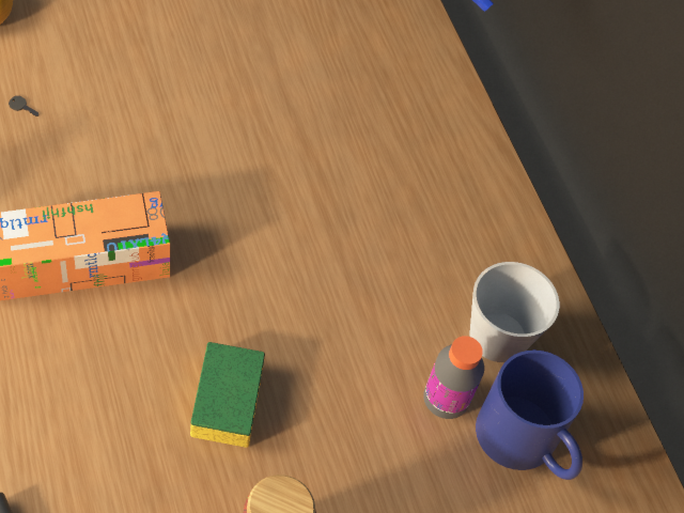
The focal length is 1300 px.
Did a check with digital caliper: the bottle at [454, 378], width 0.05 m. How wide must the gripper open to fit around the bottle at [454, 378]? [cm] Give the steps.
Real span = 5.0 cm (as stated)
No estimate is needed, so the answer is 5.0 cm.
